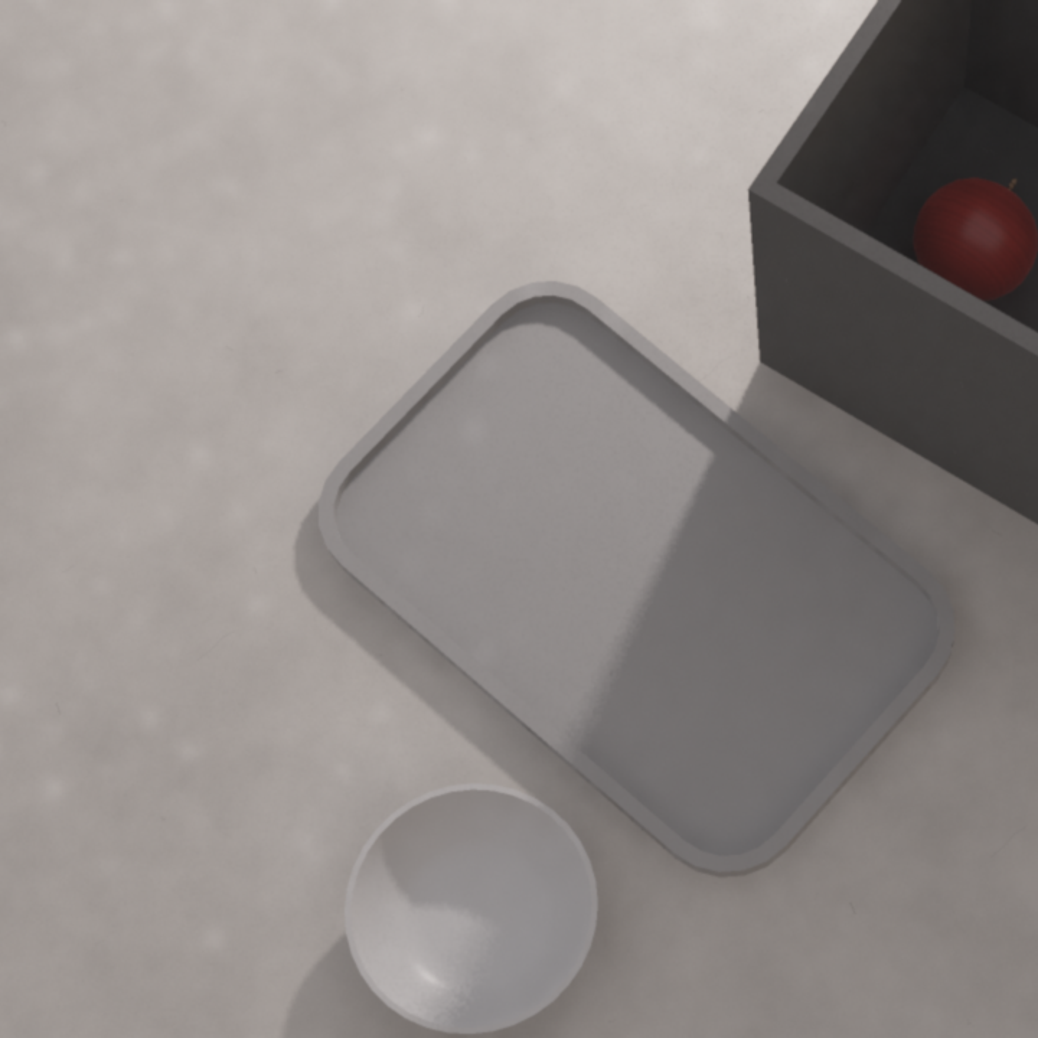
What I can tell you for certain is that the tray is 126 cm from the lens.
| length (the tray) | 25 cm. |
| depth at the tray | 126 cm. |
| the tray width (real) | 16 cm. |
